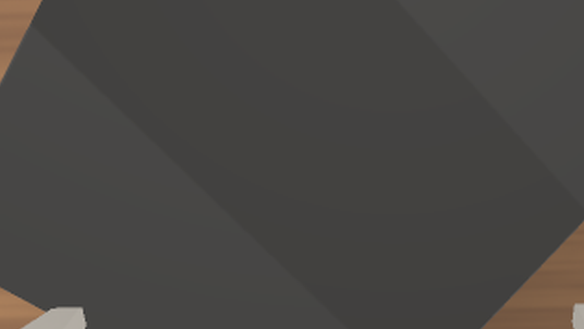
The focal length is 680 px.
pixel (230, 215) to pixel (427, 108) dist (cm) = 6
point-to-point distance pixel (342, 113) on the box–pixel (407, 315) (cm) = 7
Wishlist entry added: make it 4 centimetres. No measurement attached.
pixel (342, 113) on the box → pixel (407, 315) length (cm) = 7
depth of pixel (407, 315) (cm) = 20
